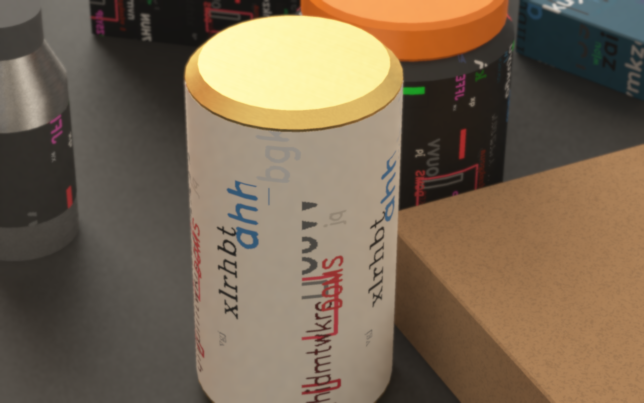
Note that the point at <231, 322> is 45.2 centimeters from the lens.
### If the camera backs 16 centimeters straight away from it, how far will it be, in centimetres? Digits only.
61.2

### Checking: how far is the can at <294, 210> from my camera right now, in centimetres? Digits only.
42.6

